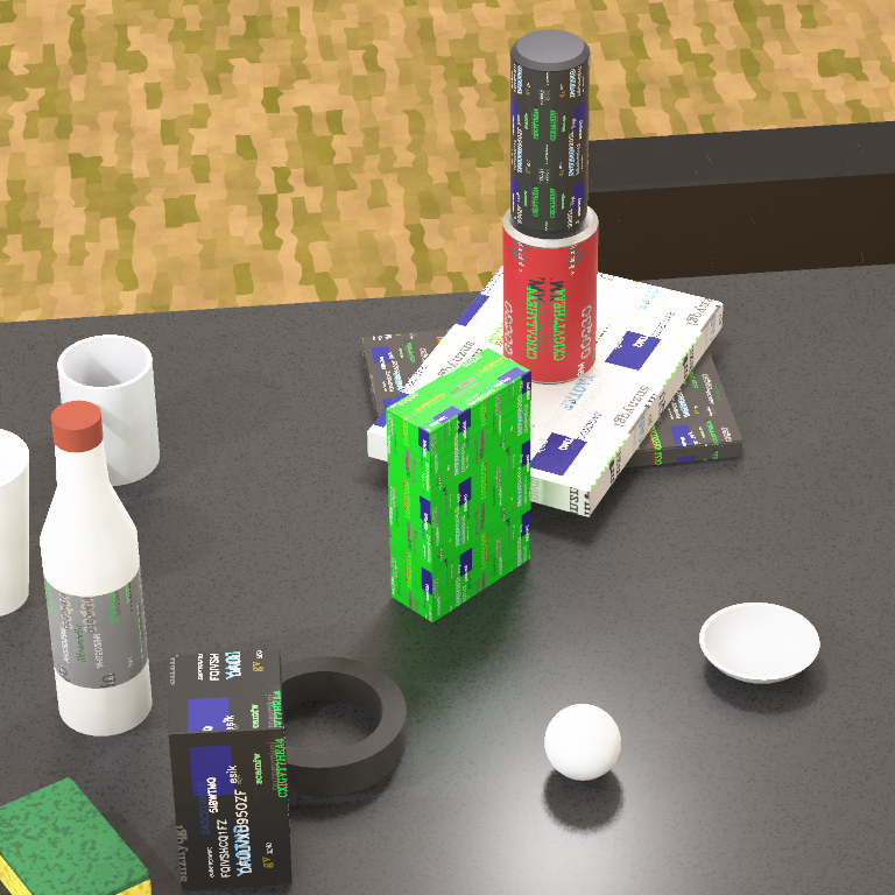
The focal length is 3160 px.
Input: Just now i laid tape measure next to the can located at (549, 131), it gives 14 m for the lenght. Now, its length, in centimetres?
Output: That 14 m doesn't fit this picture. I'd estimate 14 centimetres.
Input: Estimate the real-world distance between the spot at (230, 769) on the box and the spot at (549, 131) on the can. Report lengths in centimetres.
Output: 53 centimetres
